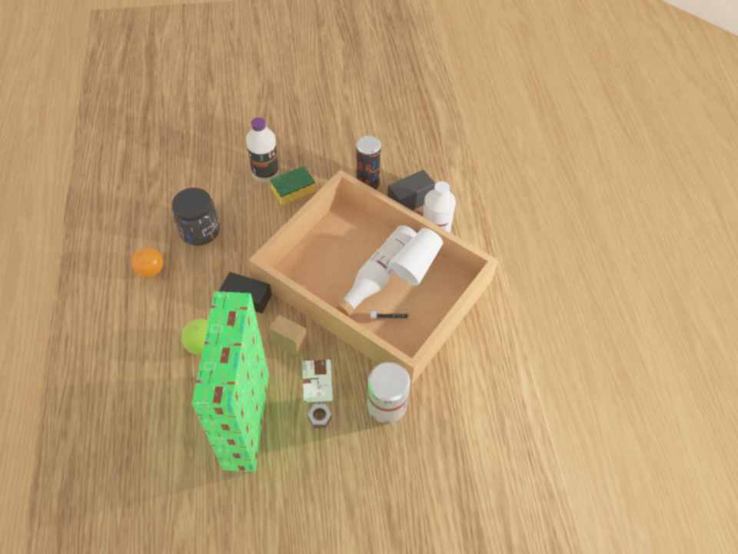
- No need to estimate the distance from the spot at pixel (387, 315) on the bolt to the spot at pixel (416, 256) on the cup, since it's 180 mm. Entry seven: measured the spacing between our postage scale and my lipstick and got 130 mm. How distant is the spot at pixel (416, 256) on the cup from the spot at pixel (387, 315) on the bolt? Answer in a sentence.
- The straight-line distance between the spot at pixel (387, 315) on the bolt and the spot at pixel (416, 256) on the cup is 180 mm.
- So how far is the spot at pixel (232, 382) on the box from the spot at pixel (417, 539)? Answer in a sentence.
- Measured in 3D, the distance from the spot at pixel (232, 382) on the box to the spot at pixel (417, 539) is 591 mm.
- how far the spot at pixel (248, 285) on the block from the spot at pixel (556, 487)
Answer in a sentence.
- The vector from the spot at pixel (248, 285) on the block to the spot at pixel (556, 487) has a length of 939 mm.
